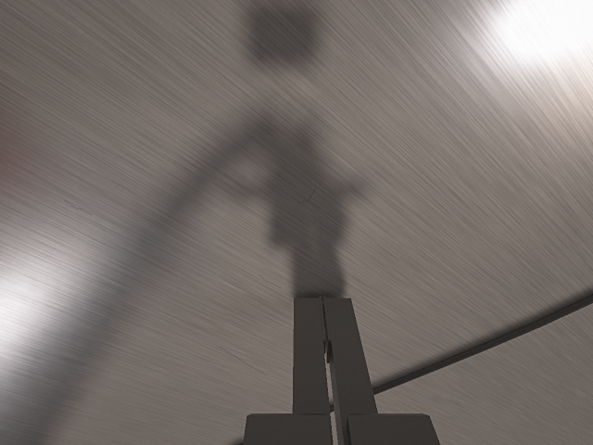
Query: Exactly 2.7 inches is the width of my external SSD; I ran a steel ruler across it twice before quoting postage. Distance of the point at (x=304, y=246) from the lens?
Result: about 4.1 inches
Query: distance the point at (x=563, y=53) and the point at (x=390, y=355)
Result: about 5.1 inches
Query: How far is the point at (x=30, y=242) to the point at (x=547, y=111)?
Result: about 6.7 inches
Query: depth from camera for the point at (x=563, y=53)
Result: about 3 inches
